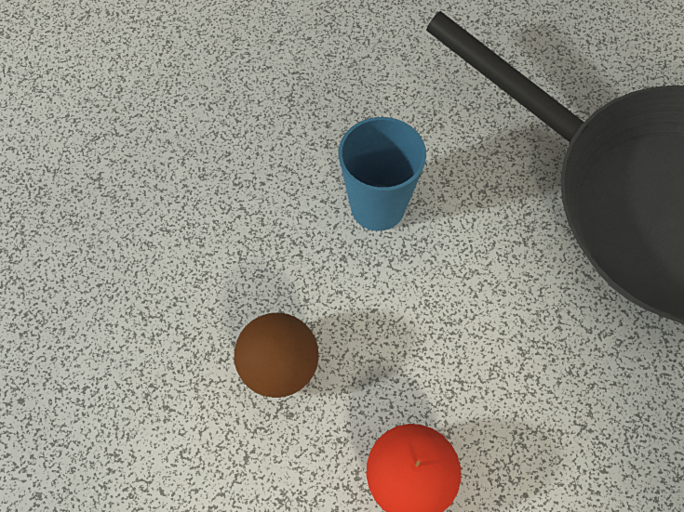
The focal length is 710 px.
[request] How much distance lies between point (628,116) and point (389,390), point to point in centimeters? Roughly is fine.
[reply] They're about 34 cm apart.
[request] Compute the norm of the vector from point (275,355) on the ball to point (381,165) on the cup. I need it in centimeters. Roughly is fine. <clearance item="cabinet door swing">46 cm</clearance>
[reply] Roughly 21 cm.
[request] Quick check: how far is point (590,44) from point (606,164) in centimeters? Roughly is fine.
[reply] Straight line: 15 cm.
